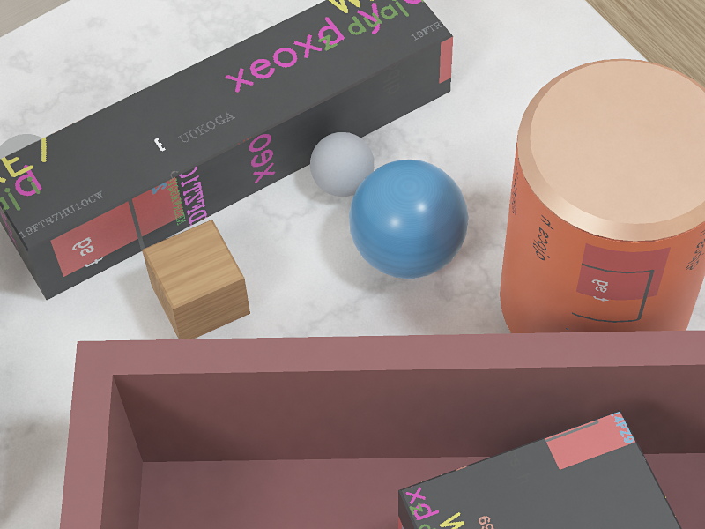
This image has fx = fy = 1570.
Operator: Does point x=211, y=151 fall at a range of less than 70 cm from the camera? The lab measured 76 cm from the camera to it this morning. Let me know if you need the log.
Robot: No.
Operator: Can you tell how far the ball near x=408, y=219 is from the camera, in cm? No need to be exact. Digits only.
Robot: 73
